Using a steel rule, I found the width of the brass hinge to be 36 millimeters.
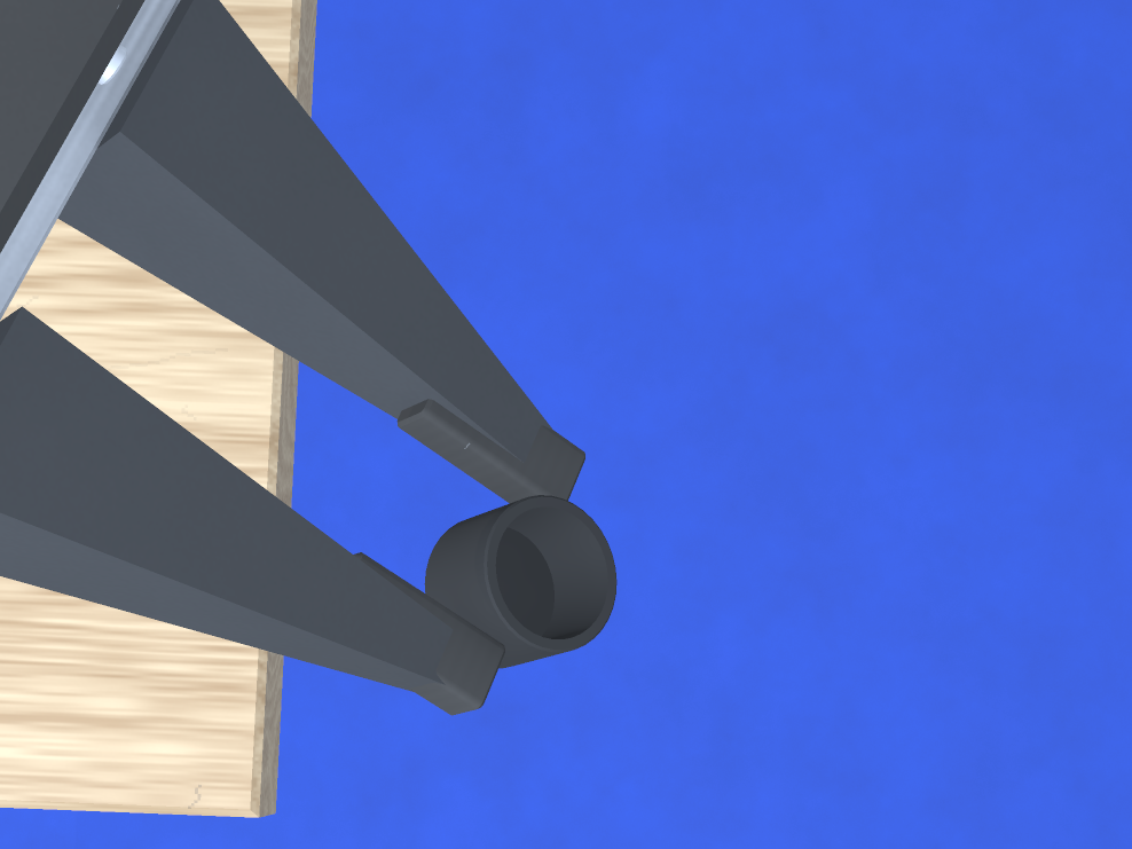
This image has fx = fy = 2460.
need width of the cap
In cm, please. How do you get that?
Depth ~ 31.2 cm
Endpoints: (451, 609), (611, 551)
Span in pixels = sqrt((611 - 451)**2 + (609 - 551)**2) = 170 px
Real span = depth * span in pixels / focal length = 31.2 * 170 / 2460 = 2.2 cm
